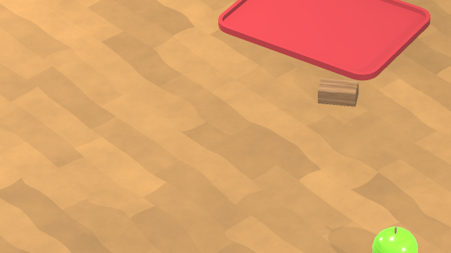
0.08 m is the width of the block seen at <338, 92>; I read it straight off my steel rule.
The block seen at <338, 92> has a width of 0.08 m.
